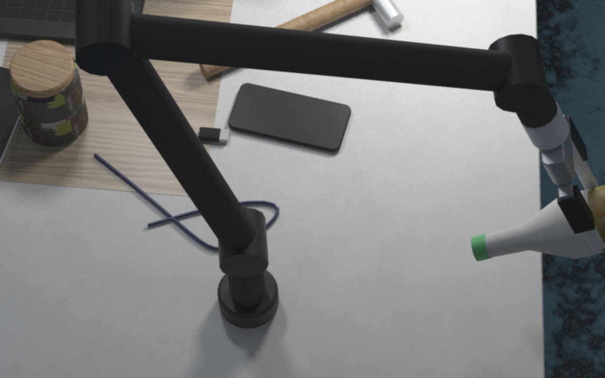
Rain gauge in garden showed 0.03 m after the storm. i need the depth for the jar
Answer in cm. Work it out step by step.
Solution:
Real size ~ 8.5 cm
Edges: (16, 101), (81, 85)
Apparent size = sqrt((81 - 16)**2 + (101 - 85)**2) = 67 px
Focal length ~ 1780 px
Depth = focal length * real size / apparent size = 1780 * 8.5 / 67 = 225.8 cm
